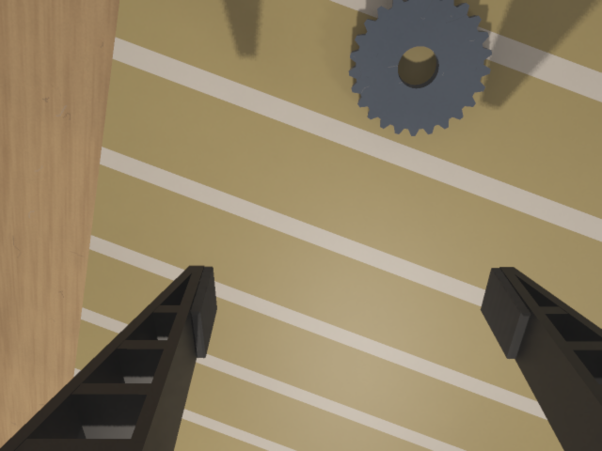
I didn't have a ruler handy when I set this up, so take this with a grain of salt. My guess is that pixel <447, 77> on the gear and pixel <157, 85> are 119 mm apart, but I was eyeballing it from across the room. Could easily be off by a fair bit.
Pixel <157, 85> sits 157 mm from the camera.
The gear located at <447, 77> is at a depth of 134 mm.
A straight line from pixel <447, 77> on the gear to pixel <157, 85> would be 95 mm long.
